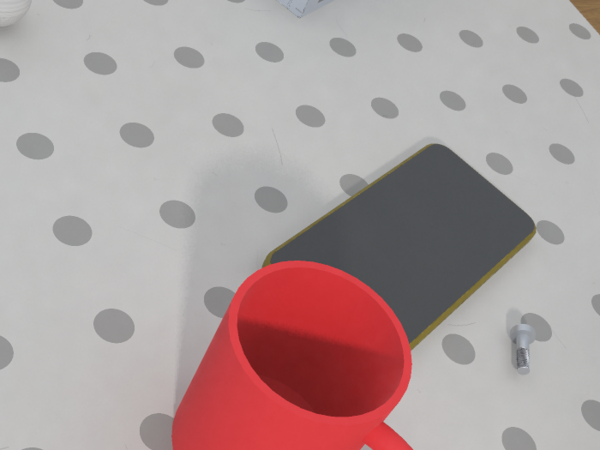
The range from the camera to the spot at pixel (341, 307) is 36.6 cm.
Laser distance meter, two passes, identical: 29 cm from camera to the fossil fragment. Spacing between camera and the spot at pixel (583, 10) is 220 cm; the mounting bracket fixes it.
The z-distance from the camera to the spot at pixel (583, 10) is 220 cm.
